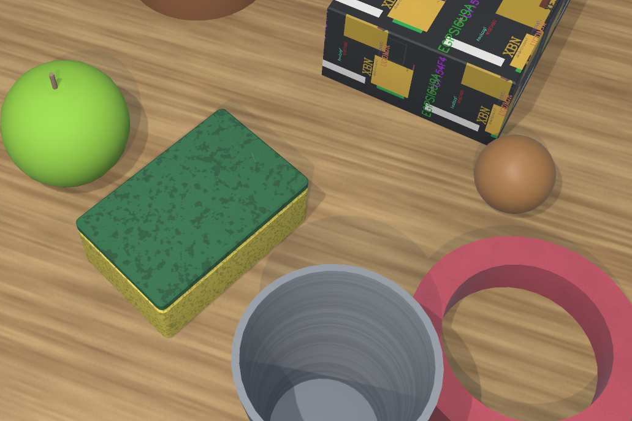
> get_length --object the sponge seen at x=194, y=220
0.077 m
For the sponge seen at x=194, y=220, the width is 0.054 m.
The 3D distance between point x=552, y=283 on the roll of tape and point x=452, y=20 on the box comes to 0.107 m.
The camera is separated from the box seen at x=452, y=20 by 0.375 m.
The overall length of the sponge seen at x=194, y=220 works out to 0.077 m.
